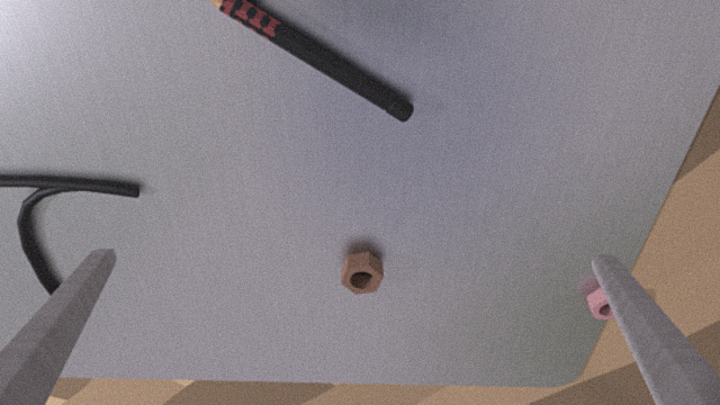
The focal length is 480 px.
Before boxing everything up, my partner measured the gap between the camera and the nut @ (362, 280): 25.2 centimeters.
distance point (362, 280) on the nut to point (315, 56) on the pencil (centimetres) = 12.2
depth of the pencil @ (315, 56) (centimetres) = 17.7
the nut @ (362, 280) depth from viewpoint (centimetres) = 25.2
